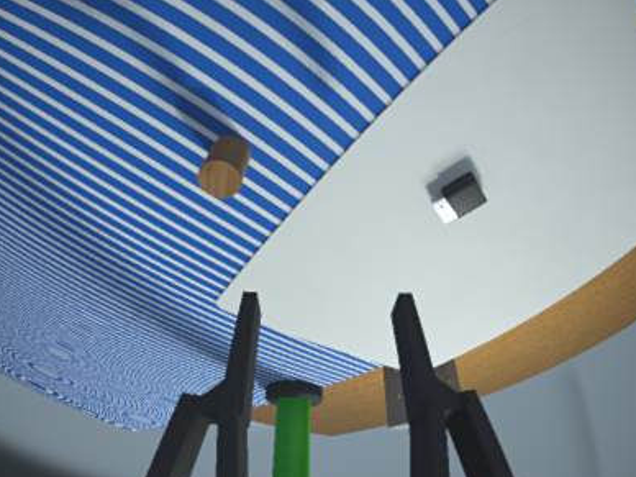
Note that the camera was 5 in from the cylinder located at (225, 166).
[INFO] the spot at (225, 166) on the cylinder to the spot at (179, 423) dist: 4 in
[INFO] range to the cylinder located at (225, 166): 5 in
